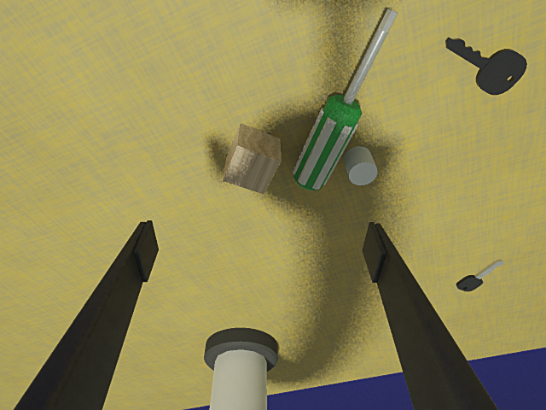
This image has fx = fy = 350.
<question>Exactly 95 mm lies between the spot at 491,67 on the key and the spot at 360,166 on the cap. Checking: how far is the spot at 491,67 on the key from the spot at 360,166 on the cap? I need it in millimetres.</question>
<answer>The 3D distance between the spot at 491,67 on the key and the spot at 360,166 on the cap comes to 95 mm.</answer>
